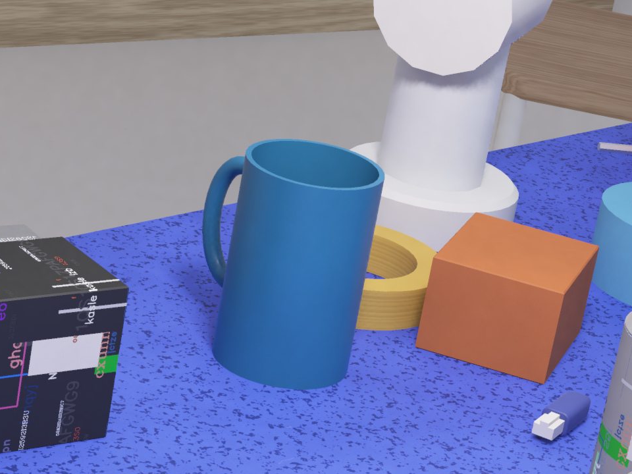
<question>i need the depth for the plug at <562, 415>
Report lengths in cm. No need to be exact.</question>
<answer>125 cm.</answer>
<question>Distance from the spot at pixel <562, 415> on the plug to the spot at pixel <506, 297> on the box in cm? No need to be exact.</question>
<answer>9 cm.</answer>
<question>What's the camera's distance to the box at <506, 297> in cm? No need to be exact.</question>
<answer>130 cm.</answer>
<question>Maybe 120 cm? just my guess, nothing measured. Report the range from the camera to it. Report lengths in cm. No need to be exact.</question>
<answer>130 cm.</answer>
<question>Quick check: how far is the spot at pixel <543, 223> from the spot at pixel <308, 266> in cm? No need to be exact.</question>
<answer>37 cm.</answer>
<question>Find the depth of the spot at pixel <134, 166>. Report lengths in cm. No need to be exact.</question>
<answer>373 cm.</answer>
